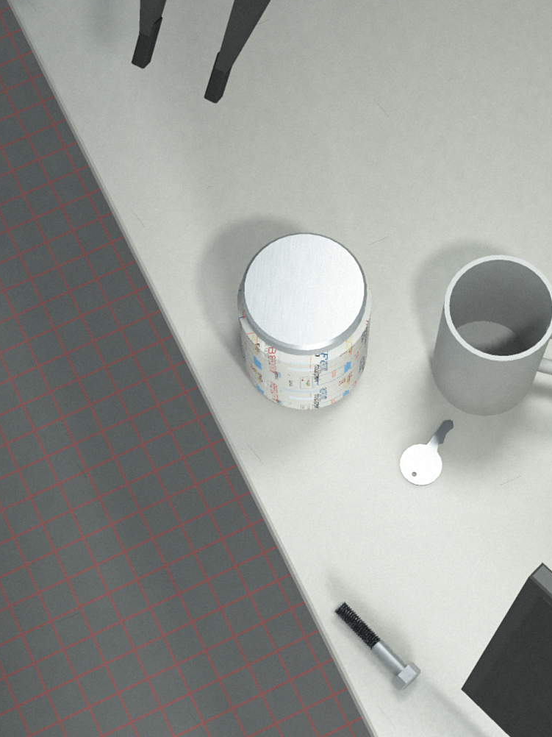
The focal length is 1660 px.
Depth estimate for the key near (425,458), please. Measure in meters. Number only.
1.083
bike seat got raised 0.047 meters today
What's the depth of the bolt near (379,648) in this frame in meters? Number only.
1.034
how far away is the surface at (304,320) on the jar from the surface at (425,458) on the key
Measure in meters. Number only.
0.148
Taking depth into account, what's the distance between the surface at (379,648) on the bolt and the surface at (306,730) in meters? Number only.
0.837
